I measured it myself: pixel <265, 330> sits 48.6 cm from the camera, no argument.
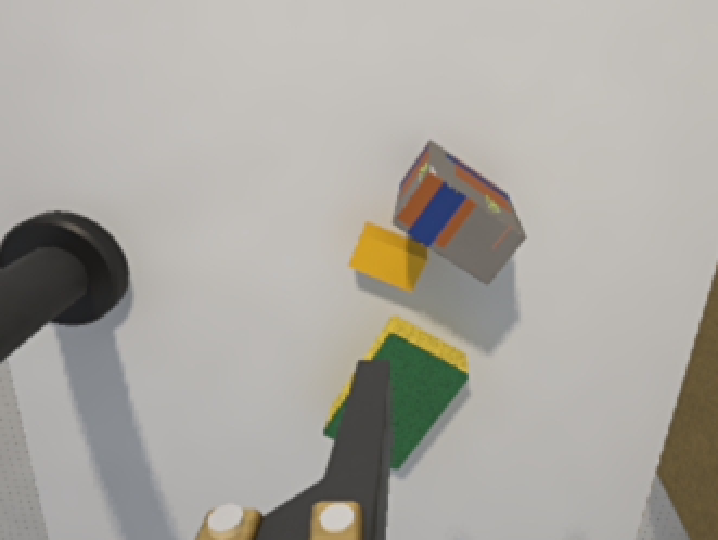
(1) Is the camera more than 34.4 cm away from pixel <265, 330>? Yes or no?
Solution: Yes.
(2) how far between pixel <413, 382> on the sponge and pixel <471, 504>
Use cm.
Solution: 17.4 cm
